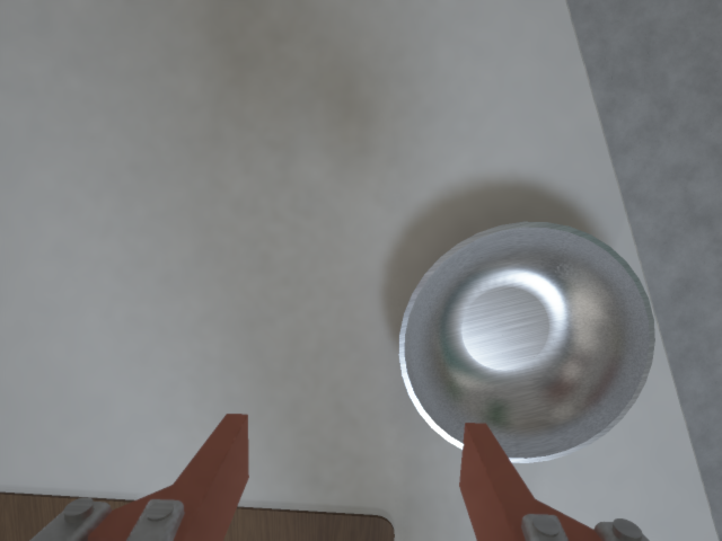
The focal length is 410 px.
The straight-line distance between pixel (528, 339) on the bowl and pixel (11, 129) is 35.9 cm.
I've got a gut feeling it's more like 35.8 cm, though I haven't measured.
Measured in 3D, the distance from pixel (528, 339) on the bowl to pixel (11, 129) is 35.9 cm.
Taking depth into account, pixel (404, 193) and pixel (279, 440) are 19.1 cm apart.
